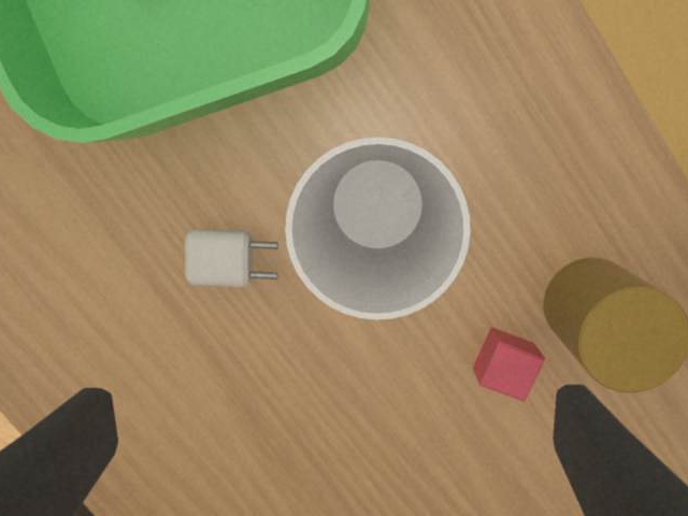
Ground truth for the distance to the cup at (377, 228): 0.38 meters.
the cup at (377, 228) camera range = 0.38 meters
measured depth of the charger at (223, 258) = 0.37 meters
